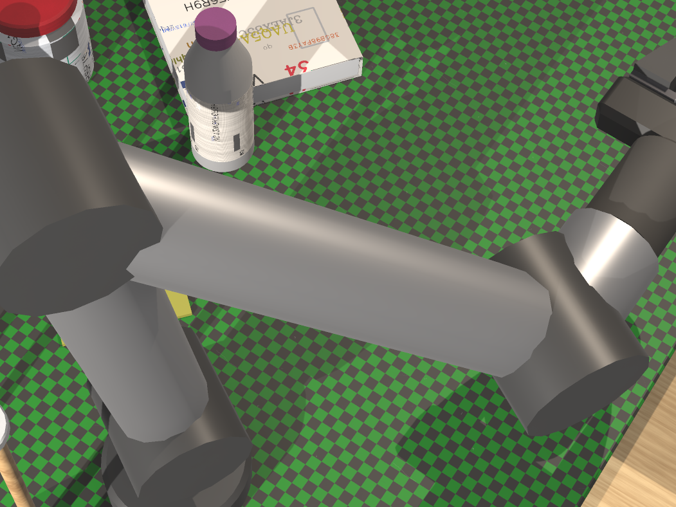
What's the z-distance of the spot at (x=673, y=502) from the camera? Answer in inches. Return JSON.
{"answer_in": 67.2}
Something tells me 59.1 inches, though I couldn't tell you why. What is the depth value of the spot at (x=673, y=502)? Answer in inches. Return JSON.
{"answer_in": 67.2}
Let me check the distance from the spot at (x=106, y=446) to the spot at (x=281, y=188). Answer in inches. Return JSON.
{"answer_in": 10.4}
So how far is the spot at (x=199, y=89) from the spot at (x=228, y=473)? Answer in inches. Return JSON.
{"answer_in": 11.5}
